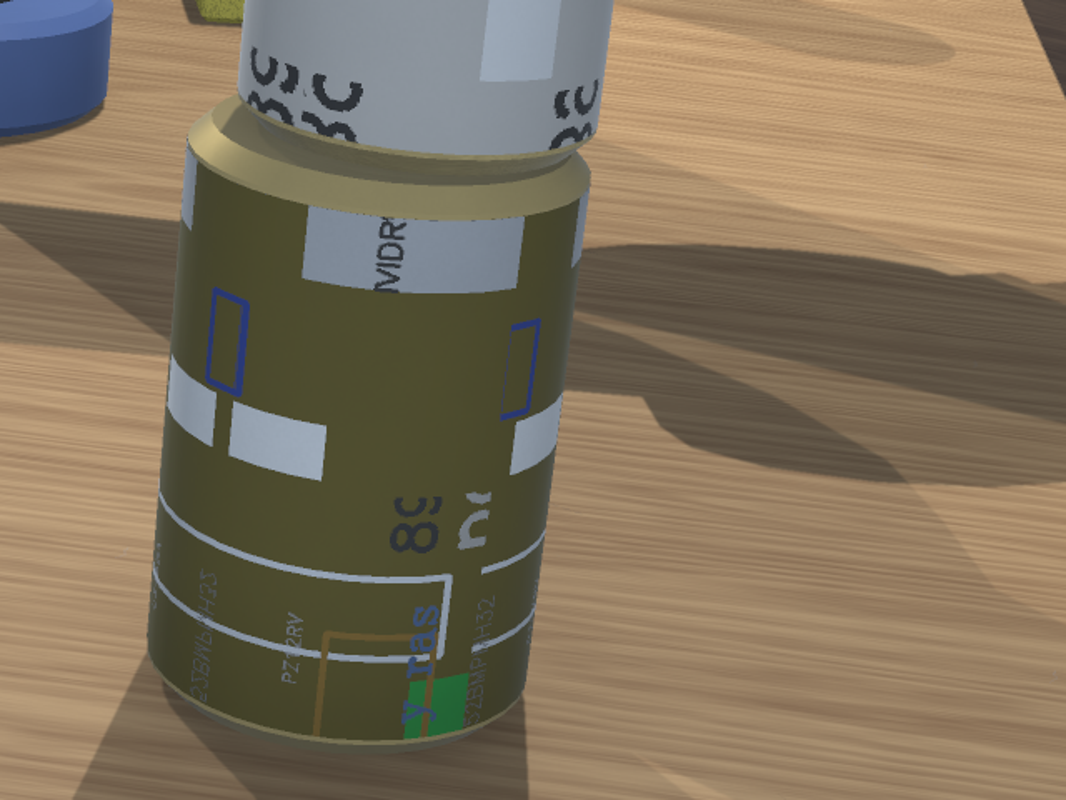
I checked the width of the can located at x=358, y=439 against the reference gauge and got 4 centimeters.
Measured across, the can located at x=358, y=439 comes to 4 centimeters.
